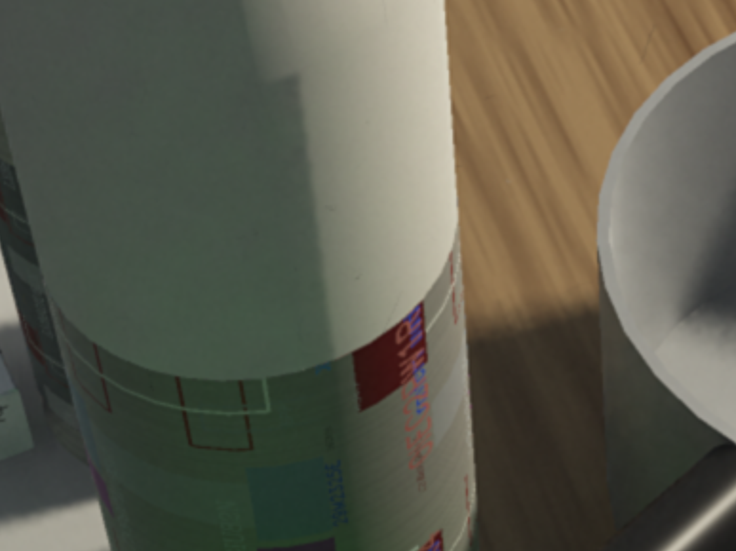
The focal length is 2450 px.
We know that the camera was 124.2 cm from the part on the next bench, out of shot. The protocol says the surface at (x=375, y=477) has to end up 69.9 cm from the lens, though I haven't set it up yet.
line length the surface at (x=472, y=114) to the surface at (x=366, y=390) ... 26.7 cm.
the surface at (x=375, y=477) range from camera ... 51.5 cm.
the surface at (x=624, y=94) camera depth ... 75 cm.
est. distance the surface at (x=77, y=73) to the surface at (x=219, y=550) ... 13.7 cm.
